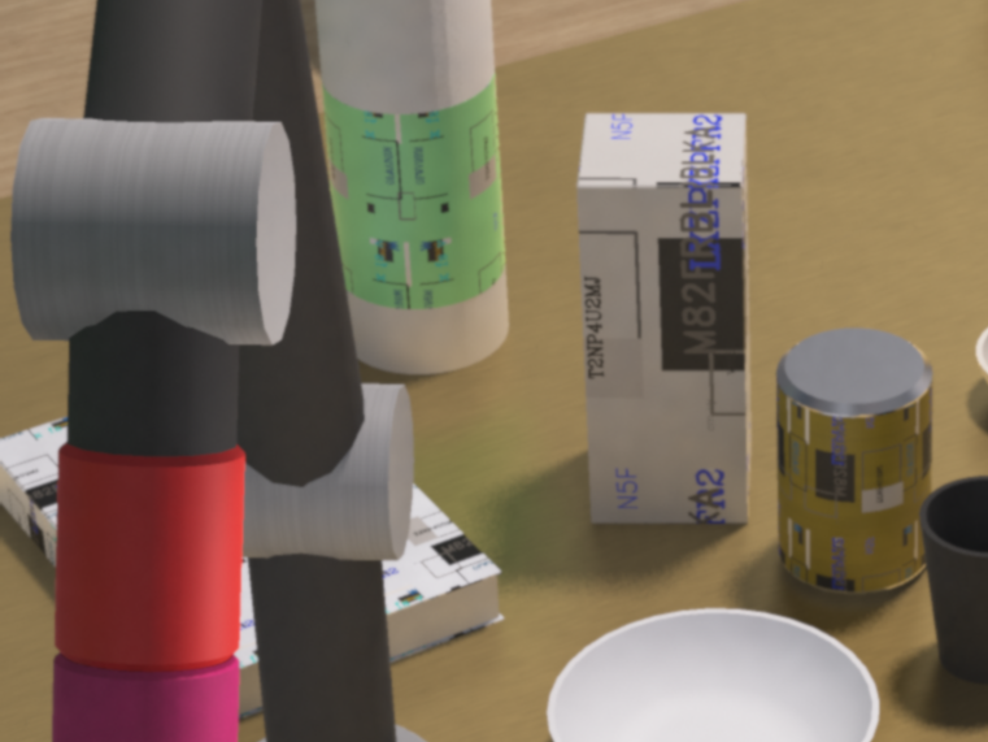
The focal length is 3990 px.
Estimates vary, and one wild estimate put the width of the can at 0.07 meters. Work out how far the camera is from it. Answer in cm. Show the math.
Physical size ≈ 7.3 cm
Edge pixels: (778, 461), (931, 461)
Size in the image = 931 - 778 = 153 px
Distance from the camera = focal length × physical size / size in the image = 3990 × 7.3 / 153 = 190.4 cm
